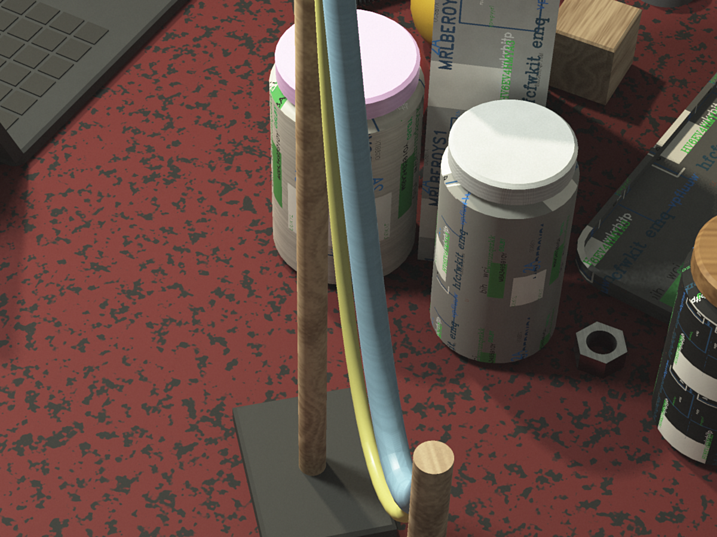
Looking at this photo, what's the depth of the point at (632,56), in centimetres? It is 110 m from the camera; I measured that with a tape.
Roughly 111 cm. The 110 m figure must have the wrong number or unit.
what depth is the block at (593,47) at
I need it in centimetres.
It's roughly 106.3 cm from the lens.
